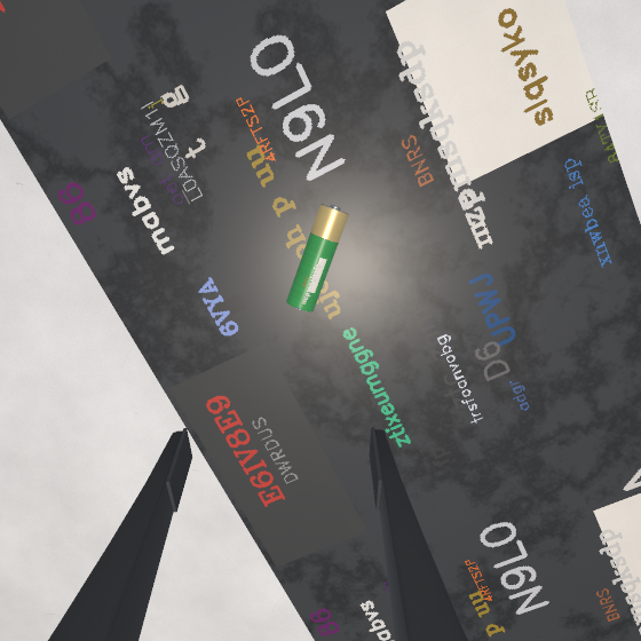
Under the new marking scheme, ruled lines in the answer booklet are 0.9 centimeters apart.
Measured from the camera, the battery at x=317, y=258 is 22.4 centimeters away.
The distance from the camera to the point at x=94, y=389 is 26.2 centimeters.
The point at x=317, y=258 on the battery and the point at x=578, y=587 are 24.4 centimeters apart.
